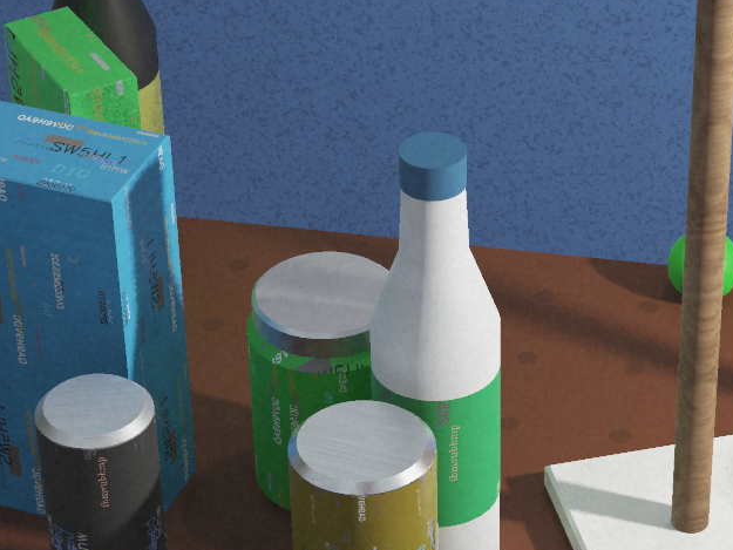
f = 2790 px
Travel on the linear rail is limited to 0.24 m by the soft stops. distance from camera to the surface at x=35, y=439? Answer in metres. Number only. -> 1.36
